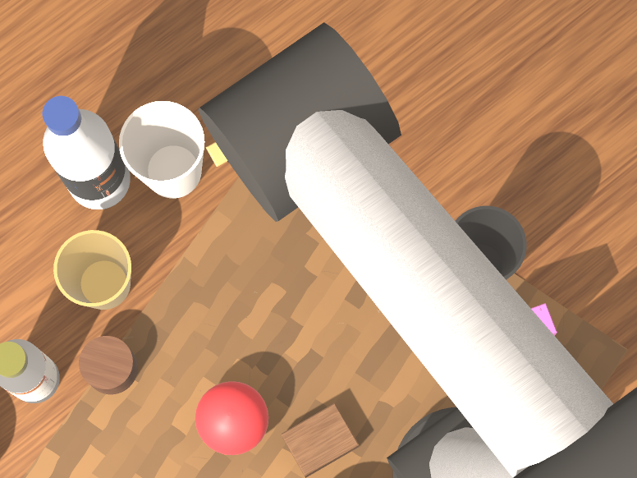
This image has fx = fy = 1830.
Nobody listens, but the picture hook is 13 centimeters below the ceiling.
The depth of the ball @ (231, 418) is 163 centimeters.
